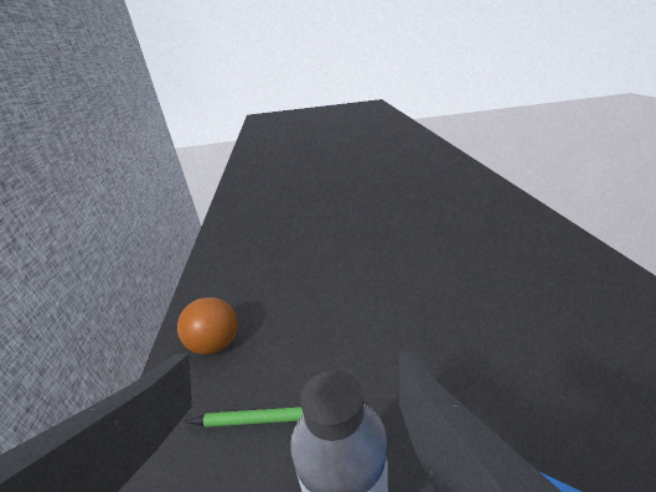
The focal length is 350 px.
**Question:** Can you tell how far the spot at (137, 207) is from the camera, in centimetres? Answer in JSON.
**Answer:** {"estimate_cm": 112.1}

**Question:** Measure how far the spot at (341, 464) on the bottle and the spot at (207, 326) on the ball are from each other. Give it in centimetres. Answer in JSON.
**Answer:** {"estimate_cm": 20.9}

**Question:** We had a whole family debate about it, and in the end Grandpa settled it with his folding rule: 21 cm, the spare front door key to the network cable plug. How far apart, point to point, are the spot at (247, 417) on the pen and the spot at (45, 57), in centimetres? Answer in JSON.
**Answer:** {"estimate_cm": 94.2}

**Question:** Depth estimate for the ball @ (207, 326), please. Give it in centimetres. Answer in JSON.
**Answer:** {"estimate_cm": 33.3}

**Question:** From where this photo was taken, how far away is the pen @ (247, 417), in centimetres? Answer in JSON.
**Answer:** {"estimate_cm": 28.5}

